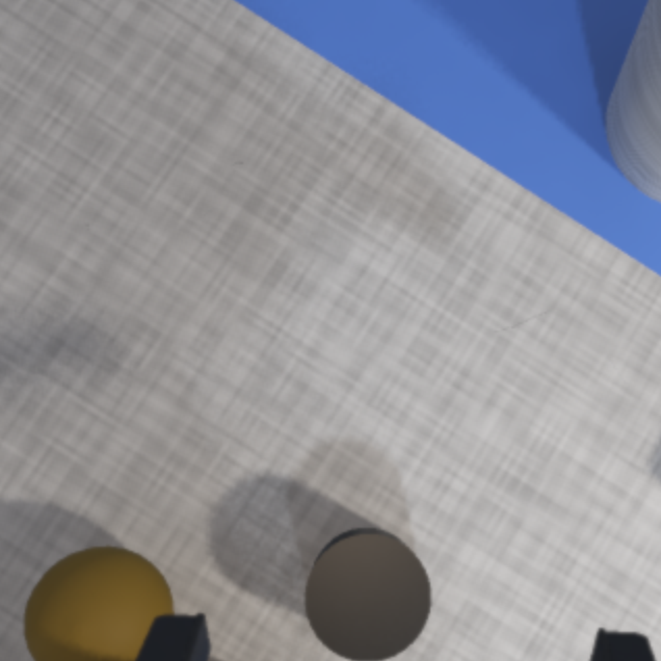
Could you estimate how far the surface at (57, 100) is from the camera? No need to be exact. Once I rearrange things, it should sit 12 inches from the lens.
11 inches from the camera.
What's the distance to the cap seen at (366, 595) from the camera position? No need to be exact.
Approximately 8 inches.
